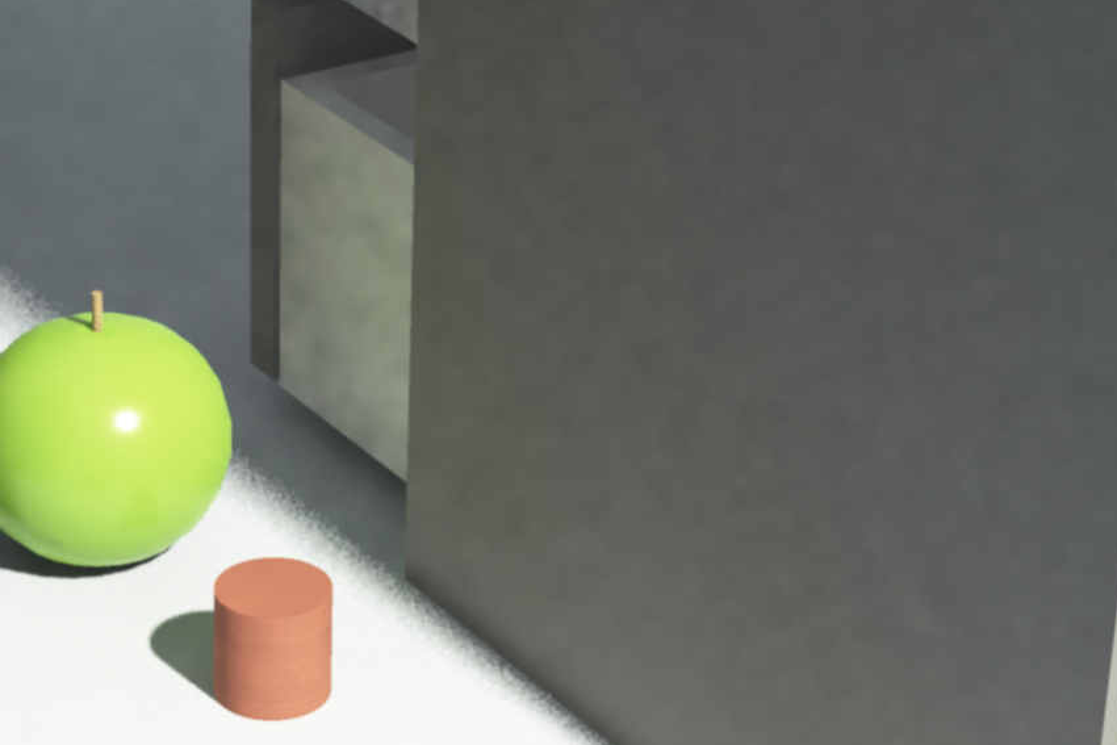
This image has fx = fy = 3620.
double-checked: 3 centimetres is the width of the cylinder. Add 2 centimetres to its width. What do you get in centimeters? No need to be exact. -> That comes to 5 centimetres.
